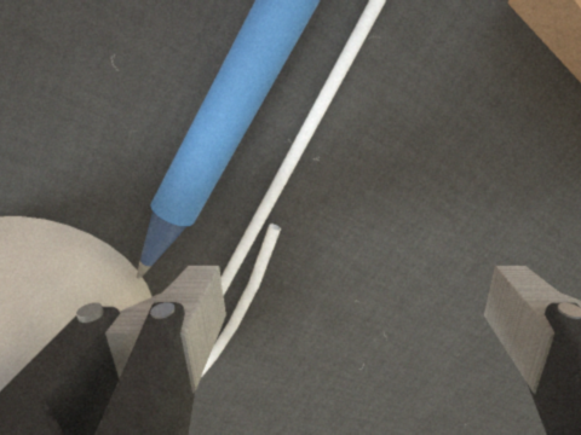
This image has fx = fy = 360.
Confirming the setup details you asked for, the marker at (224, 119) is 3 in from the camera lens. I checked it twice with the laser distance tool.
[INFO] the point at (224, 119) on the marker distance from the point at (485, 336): 5 in
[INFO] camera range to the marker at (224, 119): 3 in
